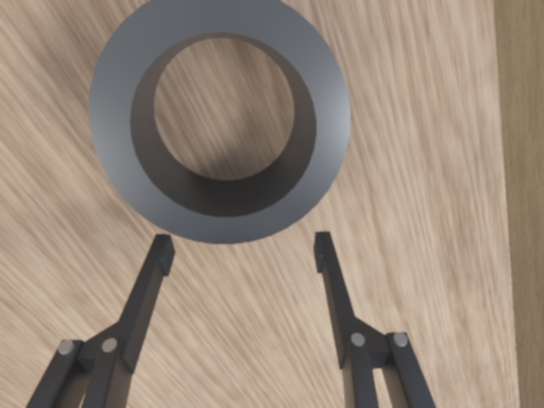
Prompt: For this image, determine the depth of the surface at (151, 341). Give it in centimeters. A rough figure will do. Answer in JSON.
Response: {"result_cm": 24}

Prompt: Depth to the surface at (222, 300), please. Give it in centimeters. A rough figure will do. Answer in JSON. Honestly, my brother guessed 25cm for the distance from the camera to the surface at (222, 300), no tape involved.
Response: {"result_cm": 23}

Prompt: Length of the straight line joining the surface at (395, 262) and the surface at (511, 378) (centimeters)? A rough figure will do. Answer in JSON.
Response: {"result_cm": 22}

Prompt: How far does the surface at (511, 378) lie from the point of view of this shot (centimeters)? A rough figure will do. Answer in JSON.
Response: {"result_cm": 32}

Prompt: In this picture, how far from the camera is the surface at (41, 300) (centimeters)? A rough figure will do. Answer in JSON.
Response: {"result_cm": 21}

